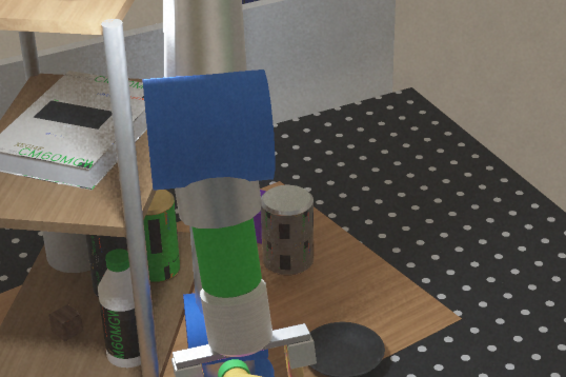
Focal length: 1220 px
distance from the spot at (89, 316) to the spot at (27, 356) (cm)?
around 11 centimeters
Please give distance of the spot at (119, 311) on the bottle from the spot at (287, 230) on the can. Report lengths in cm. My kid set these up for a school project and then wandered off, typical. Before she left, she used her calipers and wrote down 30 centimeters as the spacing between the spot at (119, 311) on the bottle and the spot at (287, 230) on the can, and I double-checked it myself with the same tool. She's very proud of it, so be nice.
30 centimeters
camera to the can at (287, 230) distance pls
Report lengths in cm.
around 173 centimeters
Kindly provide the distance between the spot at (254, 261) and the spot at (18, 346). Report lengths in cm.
around 72 centimeters
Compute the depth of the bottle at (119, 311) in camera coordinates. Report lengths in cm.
around 154 centimeters
